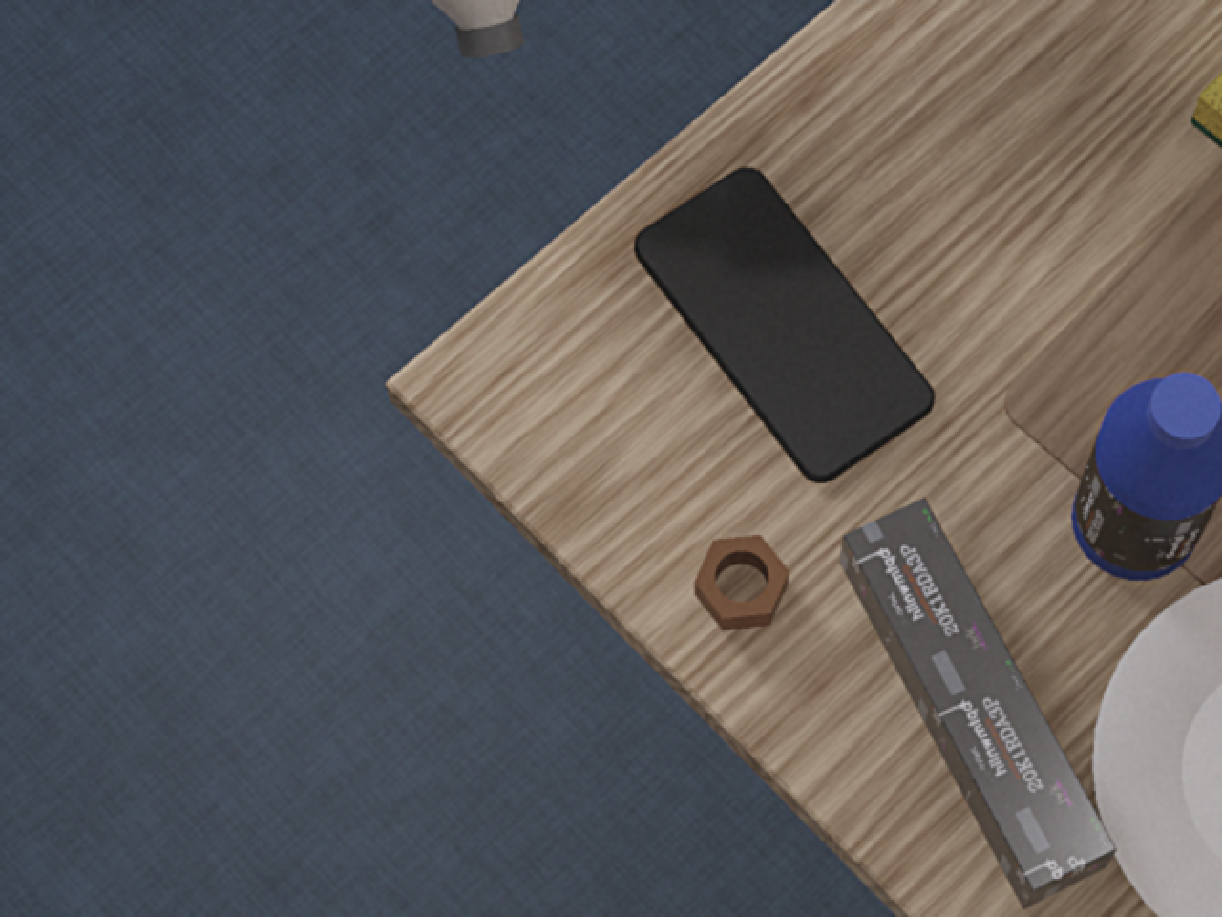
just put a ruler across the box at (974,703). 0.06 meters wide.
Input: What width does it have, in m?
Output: 0.06 meters.
